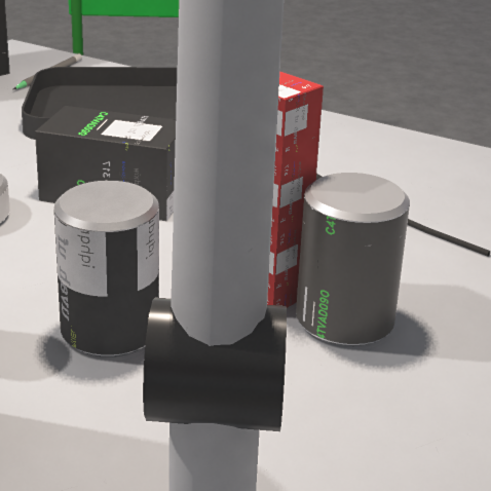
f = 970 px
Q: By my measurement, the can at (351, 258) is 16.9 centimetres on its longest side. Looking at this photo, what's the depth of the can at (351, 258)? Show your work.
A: True size ≈ 16.9 cm (as stated)
Opposite edges: (344, 345), (359, 172)
Size in the image = √((359 - 344)² + (345 - 172)²) = 174 px
Depth = focal length × true size / size in the image = 970 × 16.9 / 174 = 94.2 cm
